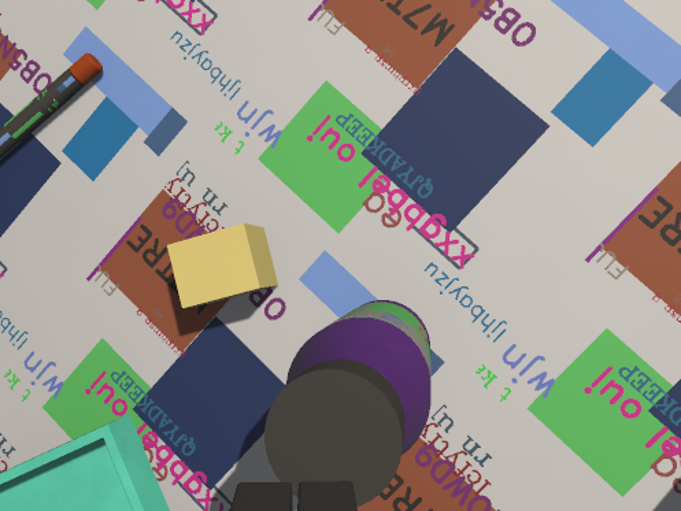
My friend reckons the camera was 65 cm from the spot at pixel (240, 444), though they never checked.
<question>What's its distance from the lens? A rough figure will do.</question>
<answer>About 26 cm from the camera.</answer>
